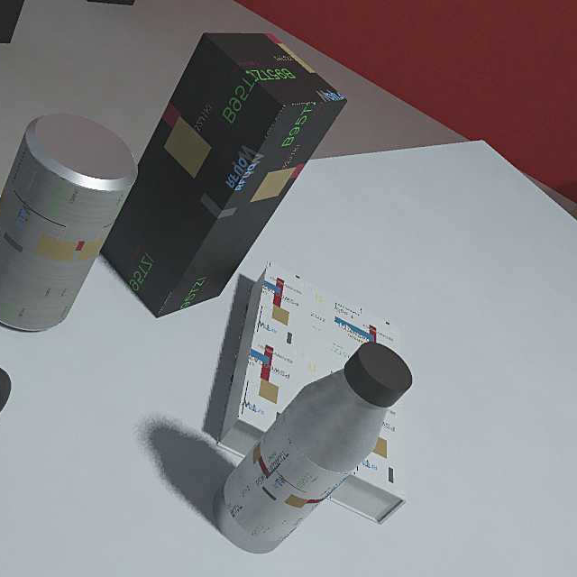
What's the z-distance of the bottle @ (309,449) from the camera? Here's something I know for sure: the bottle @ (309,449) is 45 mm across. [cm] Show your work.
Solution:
Actual size ≈ 4.5 cm (your figure)
Opposite edges: (279, 415), (345, 478)
Size in the image = sqrt((345 - 279)^2 + (478 - 415)^2) = 91 px
Focal length ≈ 800 px
Distance = focal length * actual size / size in the image = 800 * 4.5 / 91 = 39.6 cm
